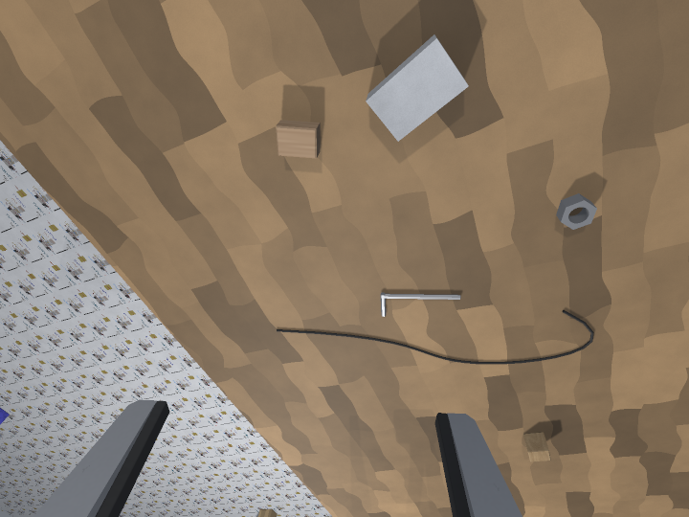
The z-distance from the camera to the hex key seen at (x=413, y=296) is 16.8 in.
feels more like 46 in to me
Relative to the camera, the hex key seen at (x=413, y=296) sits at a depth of 16.8 in.
